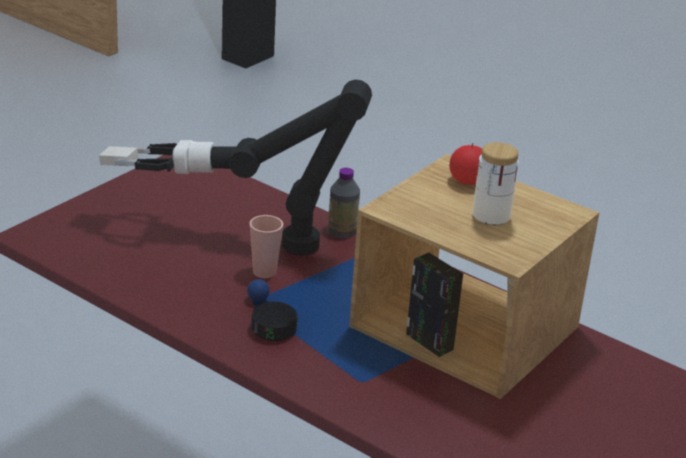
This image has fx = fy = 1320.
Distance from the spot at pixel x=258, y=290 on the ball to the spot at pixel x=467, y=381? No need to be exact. 0.4 m.
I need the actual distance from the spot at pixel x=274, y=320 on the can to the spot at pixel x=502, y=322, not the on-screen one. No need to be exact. 0.4 m.
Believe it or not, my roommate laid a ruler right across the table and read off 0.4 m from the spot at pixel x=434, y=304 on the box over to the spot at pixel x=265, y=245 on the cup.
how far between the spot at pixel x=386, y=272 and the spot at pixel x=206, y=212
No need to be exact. 0.5 m.
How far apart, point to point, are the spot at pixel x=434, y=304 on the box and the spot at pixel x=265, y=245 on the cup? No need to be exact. 0.4 m.
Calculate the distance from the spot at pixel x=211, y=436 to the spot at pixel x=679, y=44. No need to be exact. 3.5 m.
